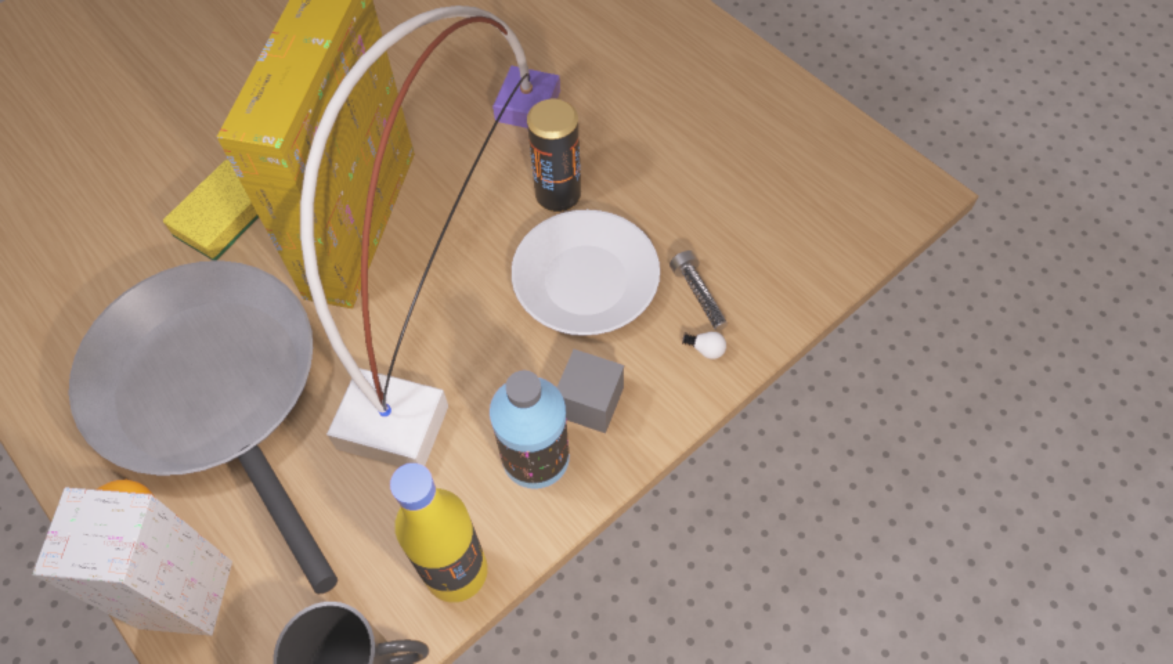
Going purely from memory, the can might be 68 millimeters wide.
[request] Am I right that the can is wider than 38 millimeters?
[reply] yes
